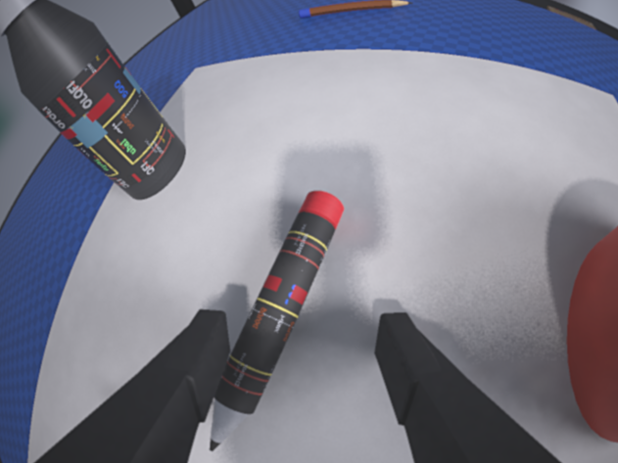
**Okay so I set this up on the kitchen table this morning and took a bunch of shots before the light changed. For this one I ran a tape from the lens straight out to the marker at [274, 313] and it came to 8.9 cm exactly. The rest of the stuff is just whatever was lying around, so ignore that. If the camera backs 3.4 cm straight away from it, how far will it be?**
12.3 cm.

